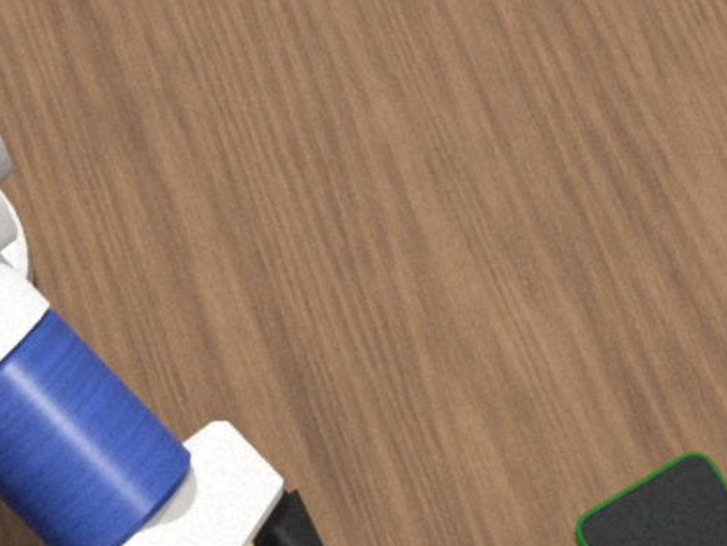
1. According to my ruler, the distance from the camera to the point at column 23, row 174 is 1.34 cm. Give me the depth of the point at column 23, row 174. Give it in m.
That 1.34 cm doesn't fit this picture. I'd estimate 1.34 m.
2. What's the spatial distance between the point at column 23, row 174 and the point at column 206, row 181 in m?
0.08 m.
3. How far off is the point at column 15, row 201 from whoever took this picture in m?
1.34 m.
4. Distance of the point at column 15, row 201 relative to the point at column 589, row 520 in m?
0.29 m.
